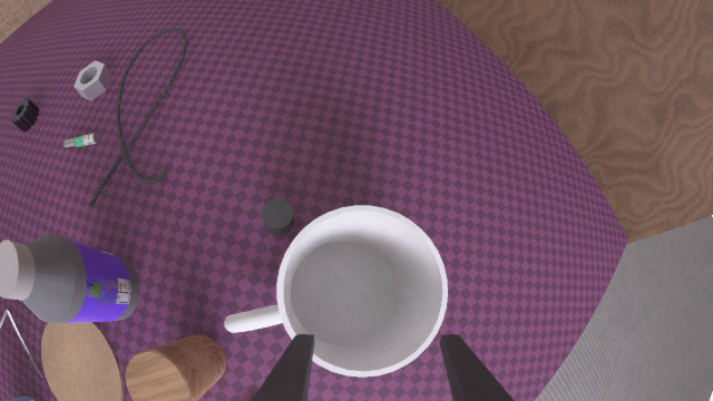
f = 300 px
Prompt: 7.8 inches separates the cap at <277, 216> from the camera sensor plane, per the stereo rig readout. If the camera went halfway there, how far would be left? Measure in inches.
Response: 3.9

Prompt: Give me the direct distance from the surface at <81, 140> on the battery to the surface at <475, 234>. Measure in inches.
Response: 15.1

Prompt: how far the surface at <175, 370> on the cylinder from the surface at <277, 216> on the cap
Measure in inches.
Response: 4.7

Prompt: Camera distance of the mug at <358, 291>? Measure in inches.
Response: 8.4

